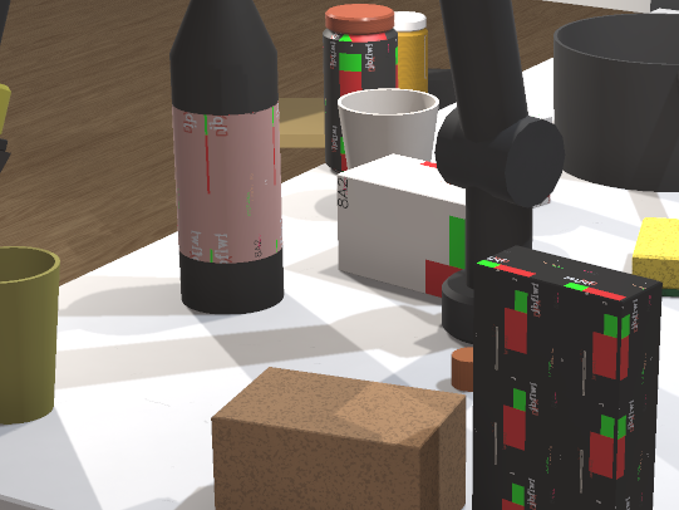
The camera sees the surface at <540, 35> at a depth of 235 inches.
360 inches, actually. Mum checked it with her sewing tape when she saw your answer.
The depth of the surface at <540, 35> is 360 inches.
